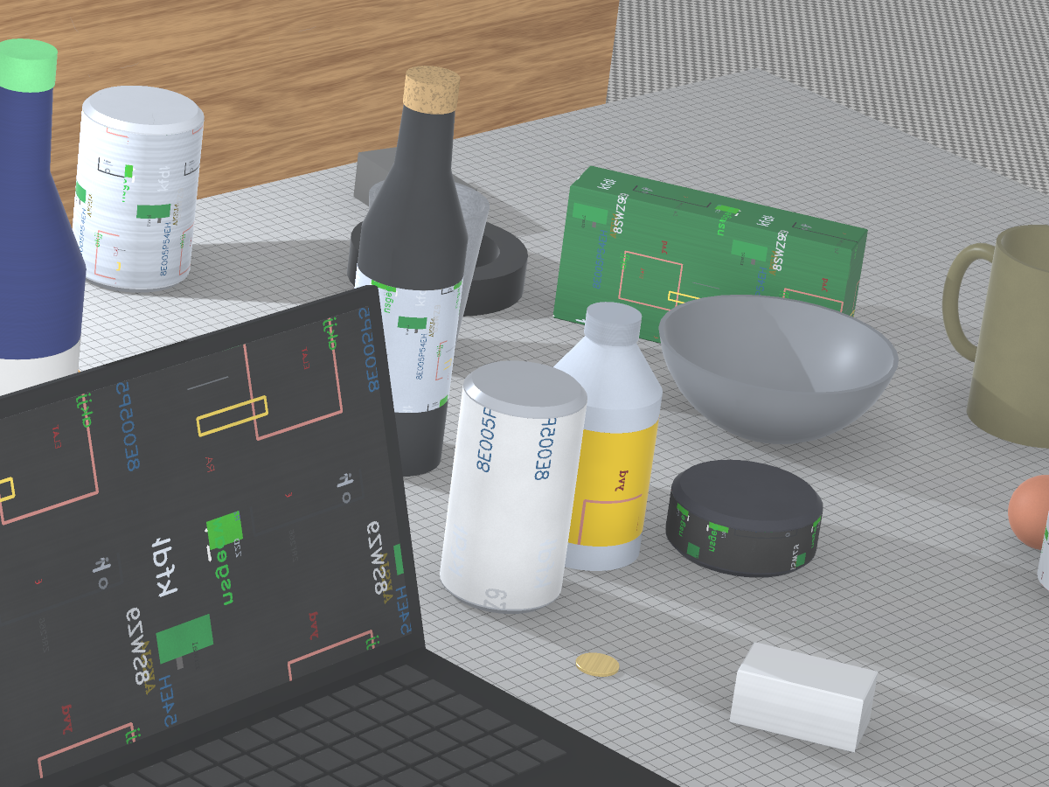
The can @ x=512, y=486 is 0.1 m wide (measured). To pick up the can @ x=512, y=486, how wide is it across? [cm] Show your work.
Real span = 10.0 cm (your figure)
There's nothing to calculate: the width is 10.0 cm.
